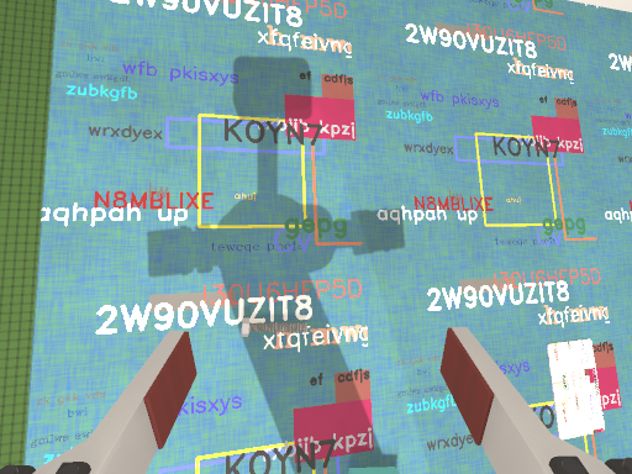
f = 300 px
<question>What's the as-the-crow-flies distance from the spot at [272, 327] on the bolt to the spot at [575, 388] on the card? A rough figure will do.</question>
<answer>12 inches.</answer>
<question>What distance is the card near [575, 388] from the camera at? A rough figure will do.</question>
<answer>11 inches.</answer>
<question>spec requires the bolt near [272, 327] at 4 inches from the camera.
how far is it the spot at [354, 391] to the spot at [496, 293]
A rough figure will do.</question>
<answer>6 inches.</answer>
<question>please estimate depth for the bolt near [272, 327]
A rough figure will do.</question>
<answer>9 inches.</answer>
